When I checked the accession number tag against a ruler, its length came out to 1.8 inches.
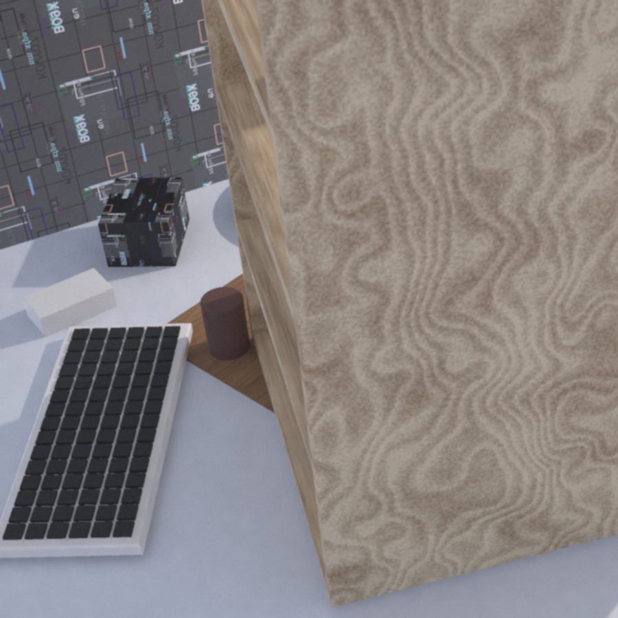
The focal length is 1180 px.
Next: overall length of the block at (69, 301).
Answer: 3.5 inches.
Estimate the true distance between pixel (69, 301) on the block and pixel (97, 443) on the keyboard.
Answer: 8.5 inches.
